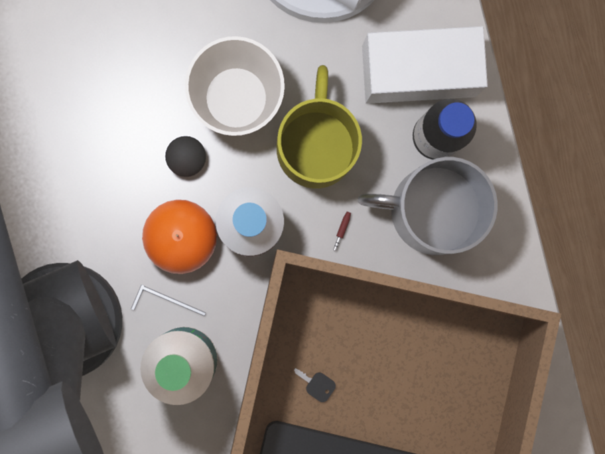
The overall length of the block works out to 0.11 m.
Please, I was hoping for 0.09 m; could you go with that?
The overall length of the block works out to 0.11 m.
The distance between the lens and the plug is 1.37 m.
